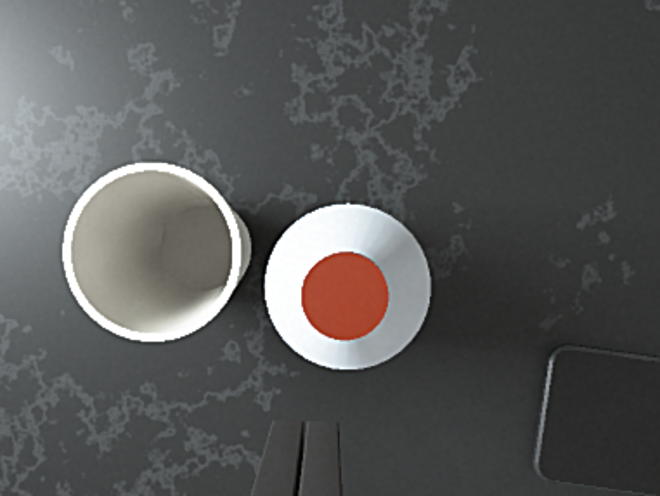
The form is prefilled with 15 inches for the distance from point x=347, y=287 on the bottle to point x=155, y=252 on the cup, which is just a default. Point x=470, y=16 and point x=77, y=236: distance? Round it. Somewhere around 9 inches.
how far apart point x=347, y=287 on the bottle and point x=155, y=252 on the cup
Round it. Roughly 7 inches in a straight line.
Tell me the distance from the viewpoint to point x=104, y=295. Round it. About 12 inches from the camera.
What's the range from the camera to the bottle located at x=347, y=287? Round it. Depth: 9 inches.
